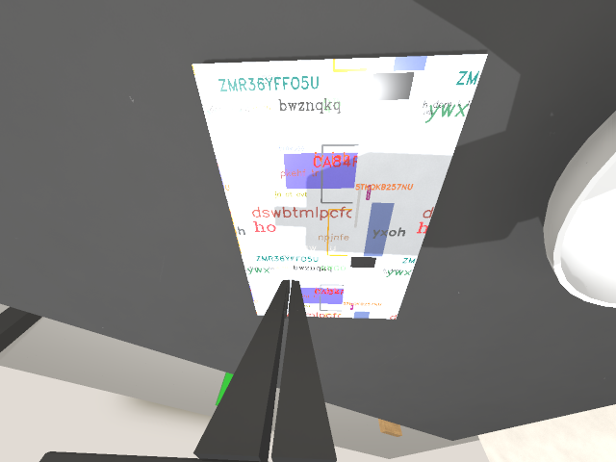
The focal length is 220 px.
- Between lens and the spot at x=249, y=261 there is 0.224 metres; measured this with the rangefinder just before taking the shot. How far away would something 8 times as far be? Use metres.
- 1.792 metres
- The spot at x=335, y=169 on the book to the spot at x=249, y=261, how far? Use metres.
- 0.127 metres
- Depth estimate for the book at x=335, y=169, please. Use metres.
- 0.165 metres
